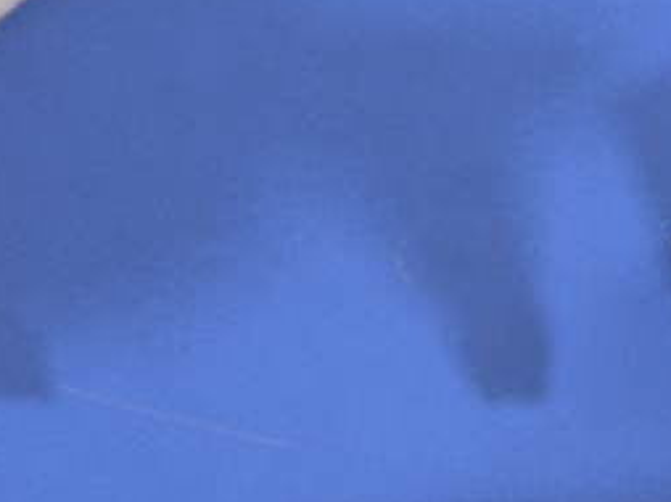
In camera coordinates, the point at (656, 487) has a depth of 13.4 centimetres.
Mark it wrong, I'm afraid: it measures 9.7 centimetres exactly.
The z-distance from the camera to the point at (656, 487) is 9.7 centimetres.
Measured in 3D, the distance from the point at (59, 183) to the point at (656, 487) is 7 centimetres.
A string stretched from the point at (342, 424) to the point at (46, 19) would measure 5 centimetres.
